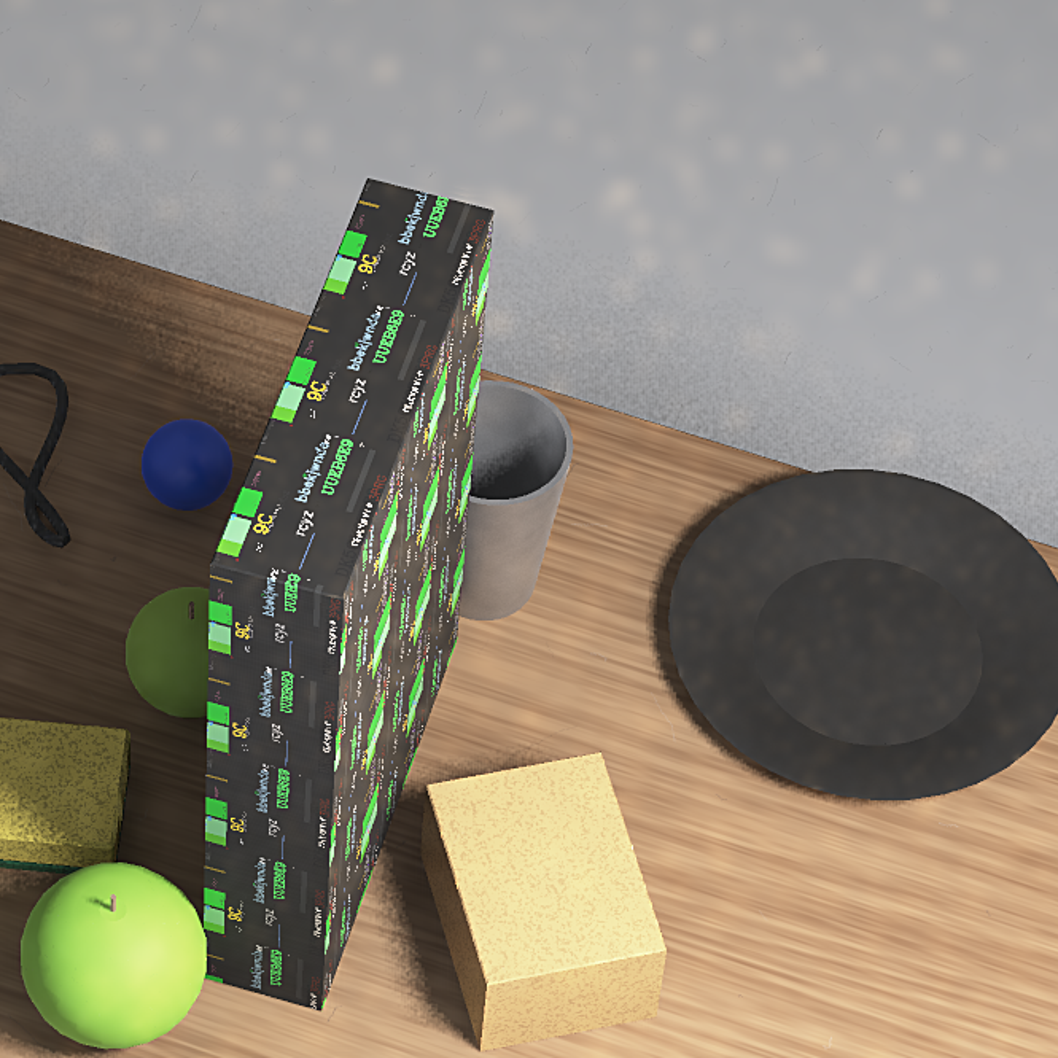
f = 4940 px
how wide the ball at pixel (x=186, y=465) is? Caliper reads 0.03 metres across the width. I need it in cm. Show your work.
True size ~ 3.0 cm, as given
There's nothing to calculate: the width is 3.0 cm.
